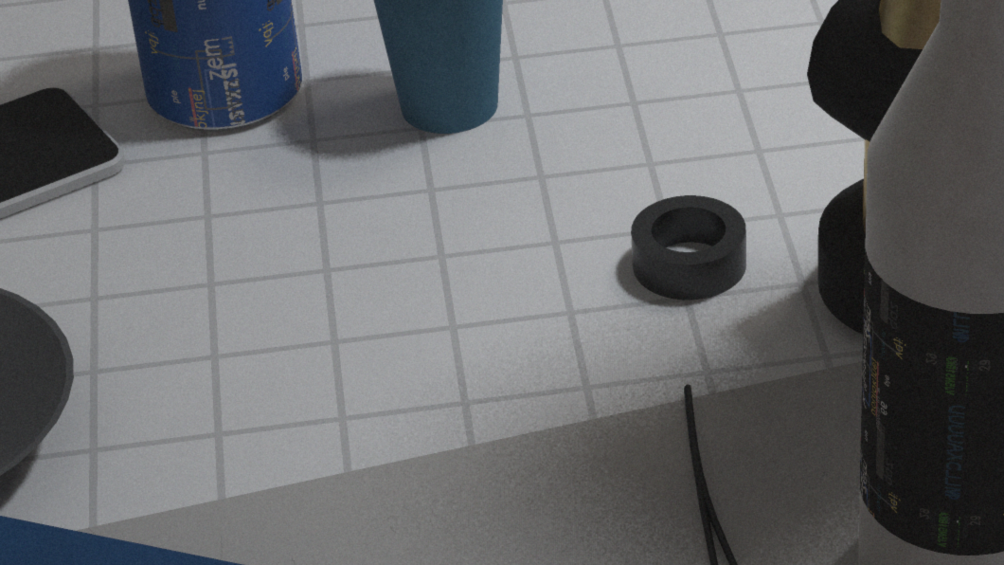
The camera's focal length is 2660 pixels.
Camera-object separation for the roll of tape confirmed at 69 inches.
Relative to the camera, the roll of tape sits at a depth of 69 inches.
